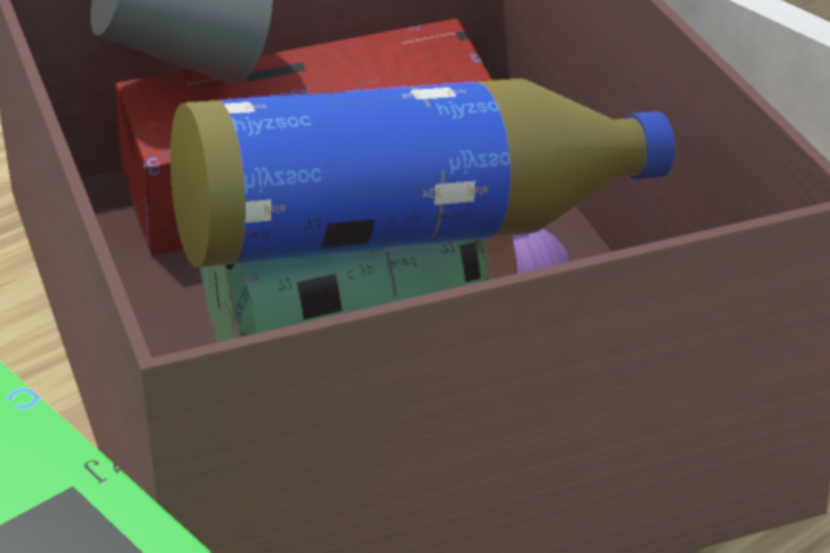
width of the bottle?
67 mm
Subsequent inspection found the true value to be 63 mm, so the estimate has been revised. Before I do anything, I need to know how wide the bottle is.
63 mm
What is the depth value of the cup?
913 mm
